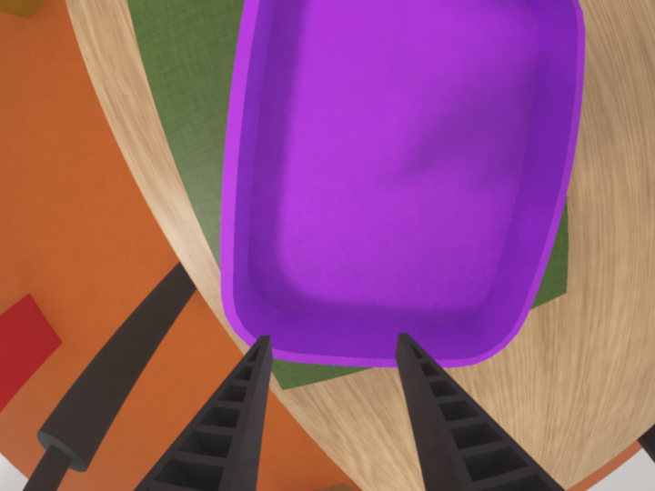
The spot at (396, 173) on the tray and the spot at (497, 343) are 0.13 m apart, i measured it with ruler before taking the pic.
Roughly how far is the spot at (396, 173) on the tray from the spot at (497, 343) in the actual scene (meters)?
0.13m
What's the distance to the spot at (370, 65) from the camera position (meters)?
0.164m
